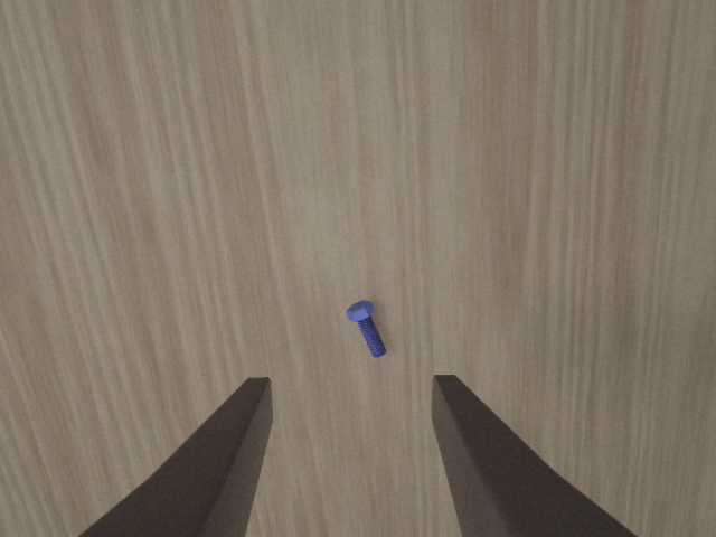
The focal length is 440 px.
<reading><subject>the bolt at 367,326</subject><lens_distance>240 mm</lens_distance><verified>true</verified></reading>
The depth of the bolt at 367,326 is 240 mm.
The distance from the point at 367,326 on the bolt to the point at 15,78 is 213 mm.
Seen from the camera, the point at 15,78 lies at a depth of 217 mm.
